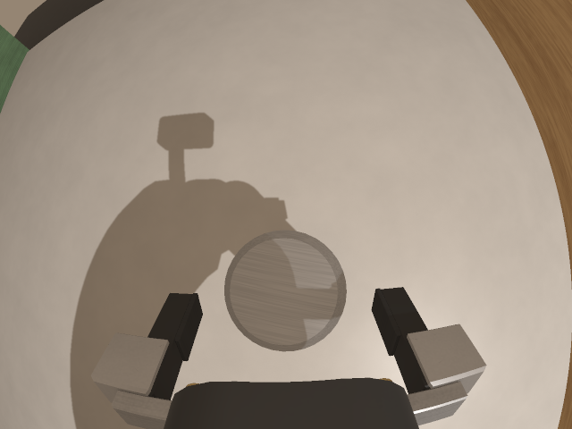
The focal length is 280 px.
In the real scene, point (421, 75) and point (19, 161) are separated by 26.2 in, point to point.
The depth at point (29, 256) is 11.4 in.
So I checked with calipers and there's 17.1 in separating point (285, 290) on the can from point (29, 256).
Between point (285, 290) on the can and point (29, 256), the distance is 17.1 in.
